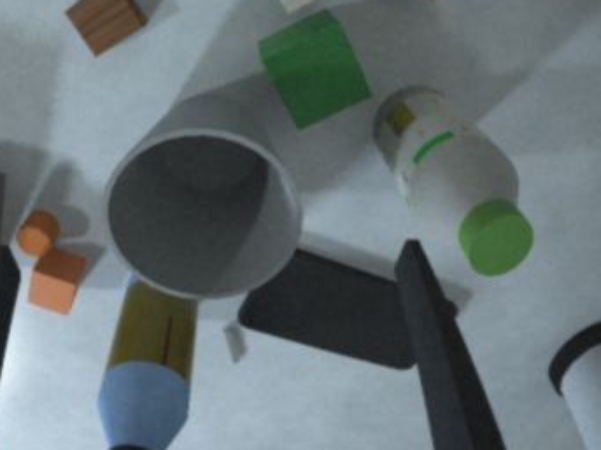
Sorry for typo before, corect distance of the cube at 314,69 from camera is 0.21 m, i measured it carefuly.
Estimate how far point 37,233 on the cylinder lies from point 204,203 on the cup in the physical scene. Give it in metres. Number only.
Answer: 0.096
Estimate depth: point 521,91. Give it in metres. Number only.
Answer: 0.264
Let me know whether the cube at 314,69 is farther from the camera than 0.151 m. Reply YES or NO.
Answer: YES
